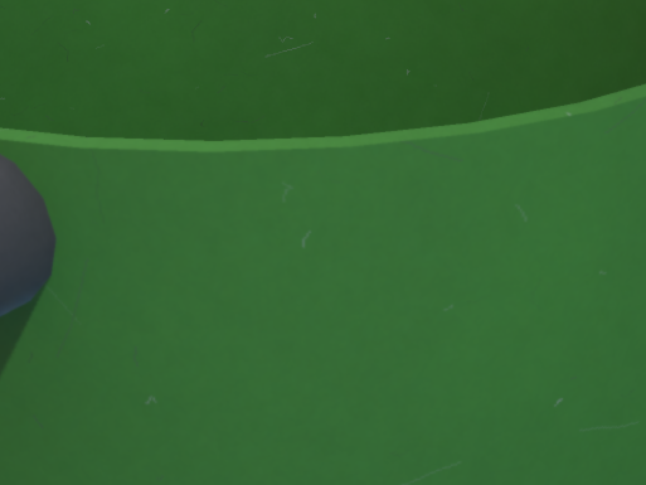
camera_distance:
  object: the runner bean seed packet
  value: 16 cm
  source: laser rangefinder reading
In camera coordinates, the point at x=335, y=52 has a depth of 35.5 cm.
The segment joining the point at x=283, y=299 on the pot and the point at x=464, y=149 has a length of 2.7 cm.
